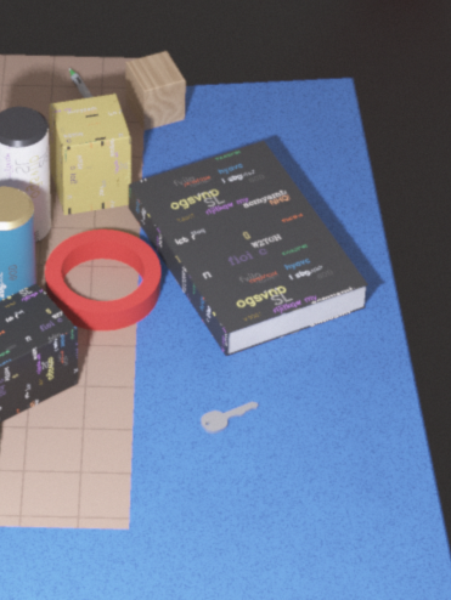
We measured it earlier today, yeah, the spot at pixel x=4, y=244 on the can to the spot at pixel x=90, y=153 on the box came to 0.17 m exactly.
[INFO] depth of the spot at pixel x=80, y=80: 2.55 m
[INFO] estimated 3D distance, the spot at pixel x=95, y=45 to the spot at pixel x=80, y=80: 1.33 m
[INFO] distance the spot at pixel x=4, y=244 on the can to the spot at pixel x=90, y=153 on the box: 0.17 m
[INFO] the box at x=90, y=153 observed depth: 2.38 m
